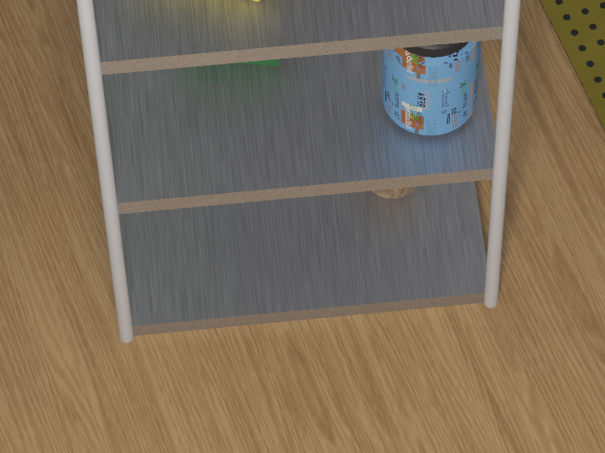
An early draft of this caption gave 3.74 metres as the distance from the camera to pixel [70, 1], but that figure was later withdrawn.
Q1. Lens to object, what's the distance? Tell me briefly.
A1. 2.89 metres or so.

